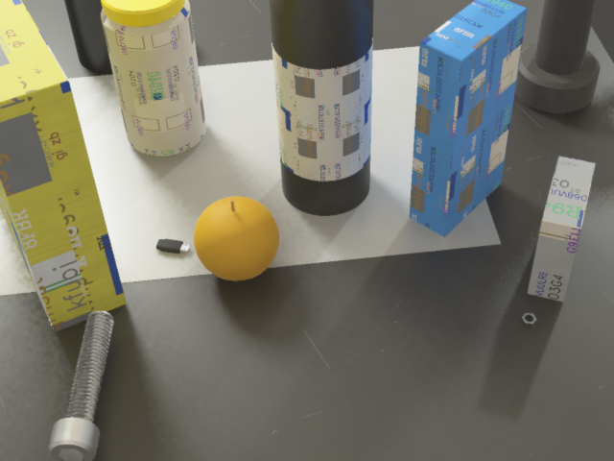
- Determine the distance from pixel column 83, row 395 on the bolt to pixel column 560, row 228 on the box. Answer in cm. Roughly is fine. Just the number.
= 35
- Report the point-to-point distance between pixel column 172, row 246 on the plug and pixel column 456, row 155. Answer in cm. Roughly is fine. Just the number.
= 24
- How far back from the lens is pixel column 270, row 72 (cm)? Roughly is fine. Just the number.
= 95
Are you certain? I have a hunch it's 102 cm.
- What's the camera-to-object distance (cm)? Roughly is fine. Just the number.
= 95
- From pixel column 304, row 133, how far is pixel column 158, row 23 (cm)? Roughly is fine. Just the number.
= 15
